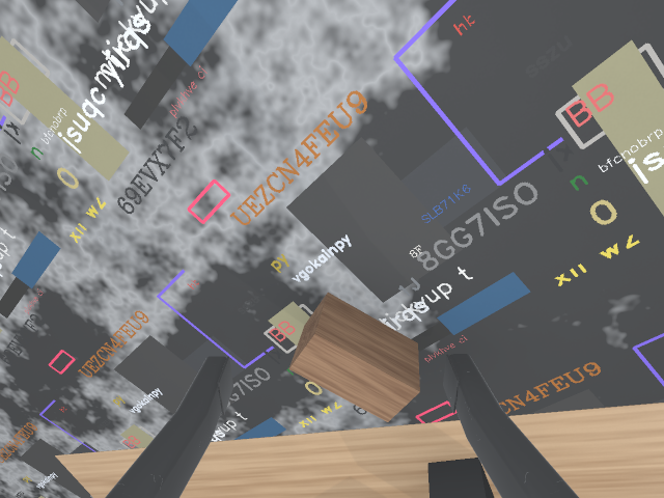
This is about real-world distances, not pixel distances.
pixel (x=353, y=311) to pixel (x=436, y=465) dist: 0.11 metres.
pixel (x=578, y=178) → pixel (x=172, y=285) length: 0.177 metres.
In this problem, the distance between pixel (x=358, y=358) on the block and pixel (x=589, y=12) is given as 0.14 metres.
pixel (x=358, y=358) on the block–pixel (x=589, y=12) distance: 0.14 metres.
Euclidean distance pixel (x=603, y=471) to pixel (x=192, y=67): 0.275 metres.
